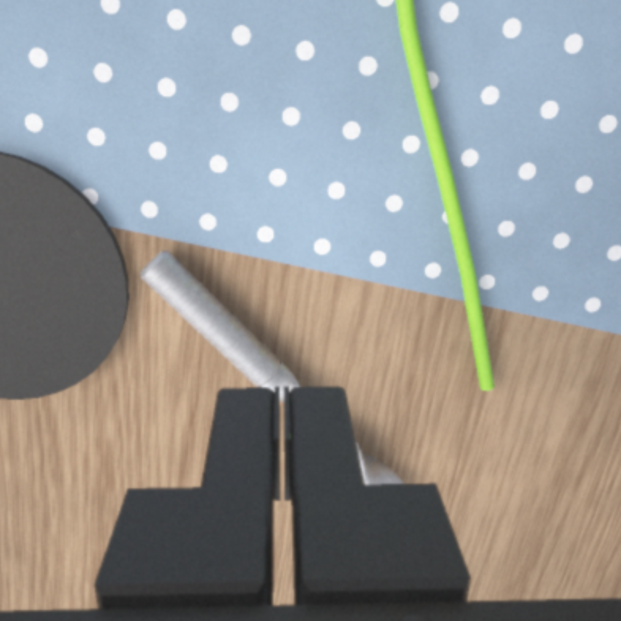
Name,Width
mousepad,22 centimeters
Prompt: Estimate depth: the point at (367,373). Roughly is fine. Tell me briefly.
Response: Along the camera's viewing axis, the point at (367,373) is 22 centimeters out.

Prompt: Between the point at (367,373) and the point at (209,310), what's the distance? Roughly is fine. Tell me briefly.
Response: Measured in 3D, the distance from the point at (367,373) to the point at (209,310) is 6 centimeters.

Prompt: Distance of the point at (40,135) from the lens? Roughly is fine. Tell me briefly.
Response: The point at (40,135) has a depth from the camera of 18 centimeters.

